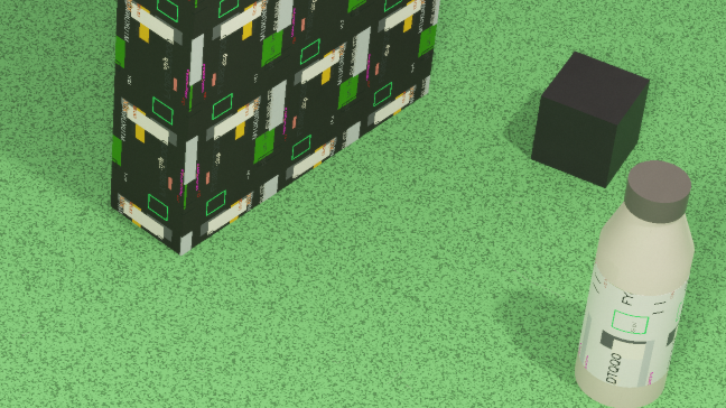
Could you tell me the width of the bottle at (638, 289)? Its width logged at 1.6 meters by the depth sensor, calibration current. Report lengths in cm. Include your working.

1.6 meters can't be right, so I'll go by the picture.
Depth ≈ 143.8 cm
Edge pixels: (592, 274), (685, 294)
Apparent size = sqrt((685 - 592)^2 + (294 - 274)^2) = 95 px
Focal length ≈ 3010 px
Actual size = depth * apparent size / focal length = 143.8 * 95 / 3010 = 4.5 cm
